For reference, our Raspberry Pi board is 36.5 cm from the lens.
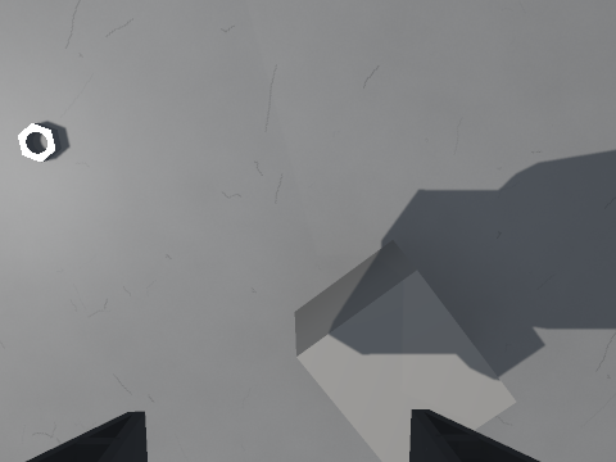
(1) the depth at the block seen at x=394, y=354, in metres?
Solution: The depth is 0.206 metres.
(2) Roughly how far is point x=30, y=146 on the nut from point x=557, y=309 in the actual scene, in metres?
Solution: roughly 0.22 metres
